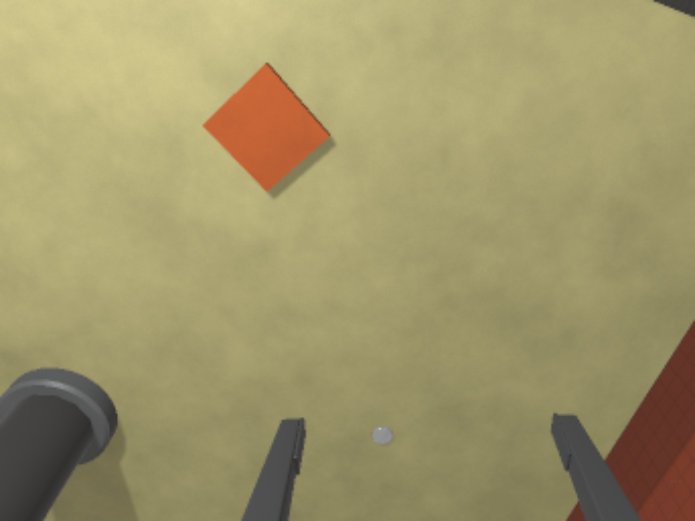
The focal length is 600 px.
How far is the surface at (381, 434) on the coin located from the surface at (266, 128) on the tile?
27.6 cm
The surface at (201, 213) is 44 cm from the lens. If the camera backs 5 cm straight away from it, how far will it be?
49 cm
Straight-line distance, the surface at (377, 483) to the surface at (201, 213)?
28.9 cm
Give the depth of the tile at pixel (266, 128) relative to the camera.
40.6 cm
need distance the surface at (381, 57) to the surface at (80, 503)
47.6 cm
